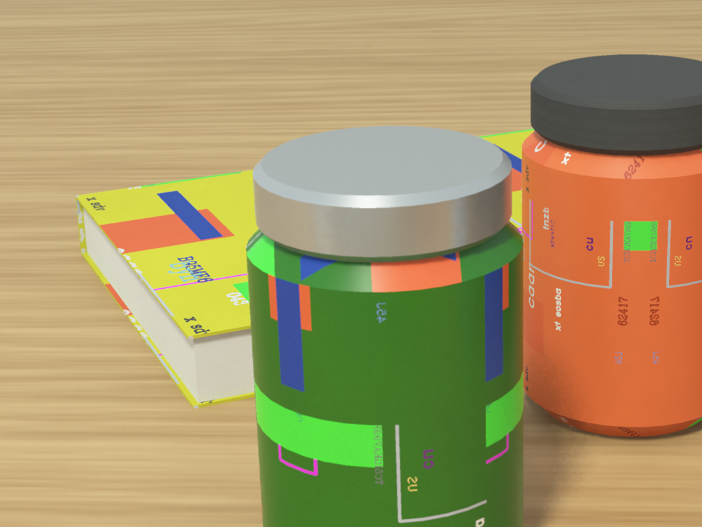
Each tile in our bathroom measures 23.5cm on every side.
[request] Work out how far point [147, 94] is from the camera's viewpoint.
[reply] Point [147, 94] sits about 85.3cm away.
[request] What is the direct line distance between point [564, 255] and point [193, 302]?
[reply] I'd say 12.4cm.
